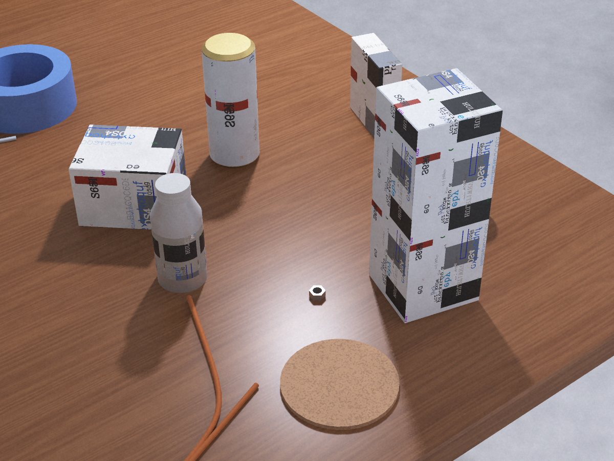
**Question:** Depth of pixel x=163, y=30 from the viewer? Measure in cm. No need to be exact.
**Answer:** 135 cm

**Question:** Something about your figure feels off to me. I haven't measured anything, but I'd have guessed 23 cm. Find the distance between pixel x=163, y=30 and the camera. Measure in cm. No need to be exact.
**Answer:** 135 cm

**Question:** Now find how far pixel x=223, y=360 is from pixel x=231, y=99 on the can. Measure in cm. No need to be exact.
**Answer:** 29 cm

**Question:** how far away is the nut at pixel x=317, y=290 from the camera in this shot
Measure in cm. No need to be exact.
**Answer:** 95 cm

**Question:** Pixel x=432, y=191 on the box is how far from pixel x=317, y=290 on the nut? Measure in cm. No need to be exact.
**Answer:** 17 cm

